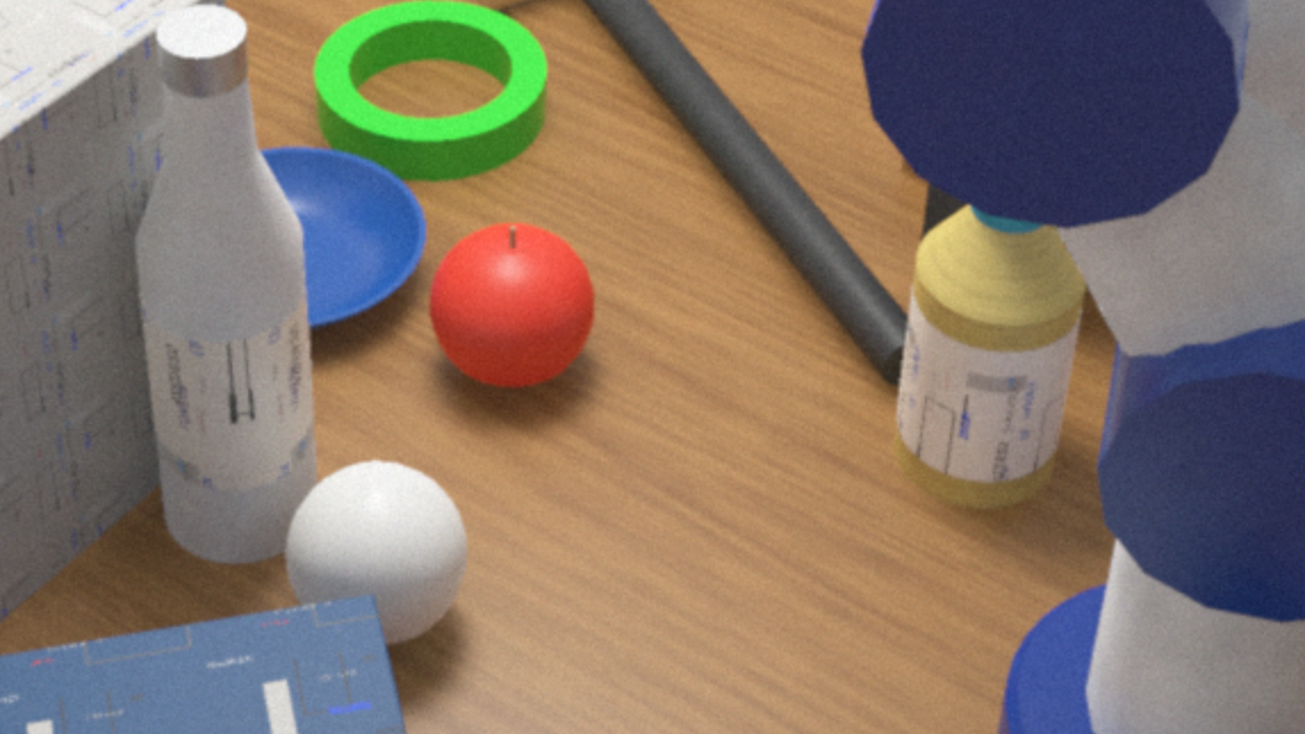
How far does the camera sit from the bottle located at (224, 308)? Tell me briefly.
95.4cm.

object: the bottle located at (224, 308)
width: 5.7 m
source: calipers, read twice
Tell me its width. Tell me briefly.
About 5.7cm, going by the photo. Is 5.7 m a typo?

